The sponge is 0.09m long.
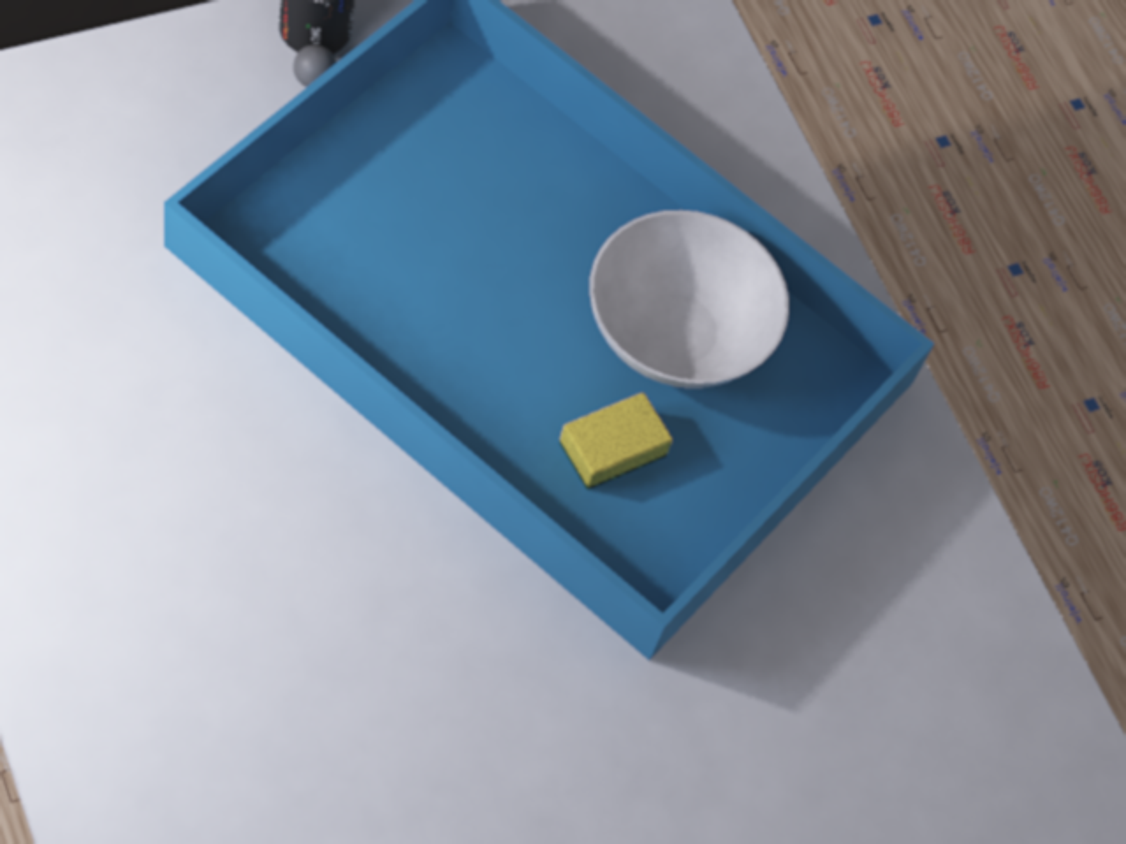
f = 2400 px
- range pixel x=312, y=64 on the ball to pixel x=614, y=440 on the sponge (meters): 0.48
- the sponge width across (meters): 0.06
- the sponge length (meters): 0.09
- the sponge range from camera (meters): 2.16
